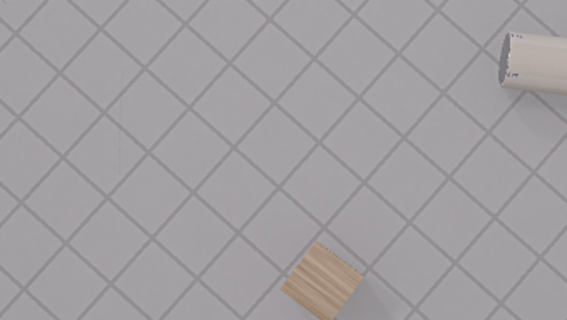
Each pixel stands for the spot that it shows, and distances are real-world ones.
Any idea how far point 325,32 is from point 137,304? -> ~0.109 m
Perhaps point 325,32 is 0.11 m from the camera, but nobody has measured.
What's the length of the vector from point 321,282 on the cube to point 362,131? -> roughly 0.054 m
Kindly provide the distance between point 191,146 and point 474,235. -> About 0.098 m.
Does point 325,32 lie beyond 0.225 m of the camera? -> yep
